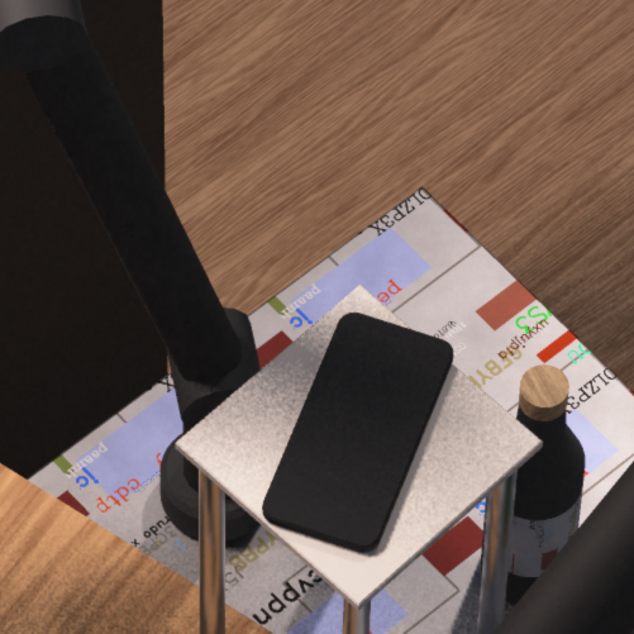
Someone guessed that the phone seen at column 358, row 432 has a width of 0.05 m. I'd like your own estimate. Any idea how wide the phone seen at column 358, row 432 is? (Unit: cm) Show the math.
Distance from the camera: about 340.0 cm
Edge pixels: (302, 409), (414, 454)
Span in the image = sqrt((414 - 302)^2 + (454 - 409)^2) = 121 px
Focal length: about 5740 px
Real span = distance from the camera * span in the image / focal length = 340.0 * 121 / 5740 = 7.2 cm
